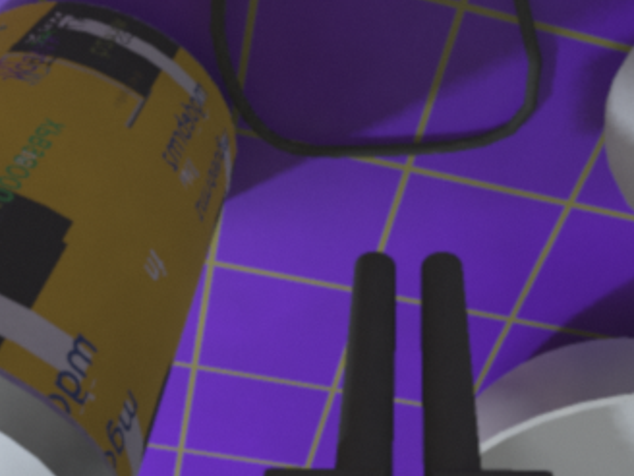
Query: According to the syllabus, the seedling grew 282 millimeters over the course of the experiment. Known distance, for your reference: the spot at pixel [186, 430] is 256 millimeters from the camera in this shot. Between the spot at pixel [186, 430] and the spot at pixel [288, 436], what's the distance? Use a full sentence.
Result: The straight-line distance between the spot at pixel [186, 430] and the spot at pixel [288, 436] is 35 millimeters.
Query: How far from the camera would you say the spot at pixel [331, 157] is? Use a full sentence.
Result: The camera sees the spot at pixel [331, 157] at a depth of 177 millimeters.
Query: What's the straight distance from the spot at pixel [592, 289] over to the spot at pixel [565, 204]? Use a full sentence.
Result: In the real scene, the spot at pixel [592, 289] and the spot at pixel [565, 204] are separated by 33 millimeters, point to point.
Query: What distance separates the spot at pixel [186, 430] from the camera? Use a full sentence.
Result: The camera sees the spot at pixel [186, 430] at a depth of 256 millimeters.
